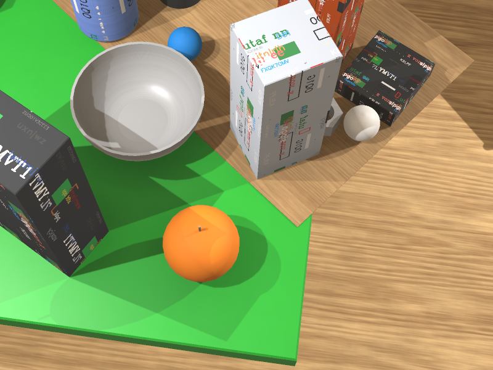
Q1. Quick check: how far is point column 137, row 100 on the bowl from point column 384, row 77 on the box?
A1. It comes to 281 mm.

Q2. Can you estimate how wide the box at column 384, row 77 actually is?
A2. 79 mm or so.

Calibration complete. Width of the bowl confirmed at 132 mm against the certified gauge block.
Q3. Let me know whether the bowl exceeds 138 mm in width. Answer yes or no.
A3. No

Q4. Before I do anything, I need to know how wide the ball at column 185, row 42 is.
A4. 35 mm wide.

